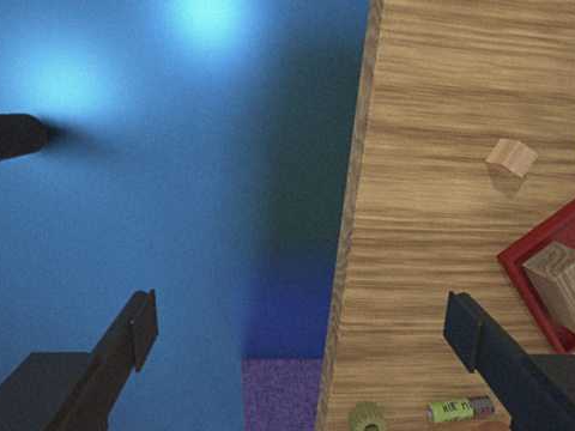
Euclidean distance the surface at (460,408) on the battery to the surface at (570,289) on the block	4.8 inches
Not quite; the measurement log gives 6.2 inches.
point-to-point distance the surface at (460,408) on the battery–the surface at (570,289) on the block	6.2 inches
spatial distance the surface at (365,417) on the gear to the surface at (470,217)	8.4 inches
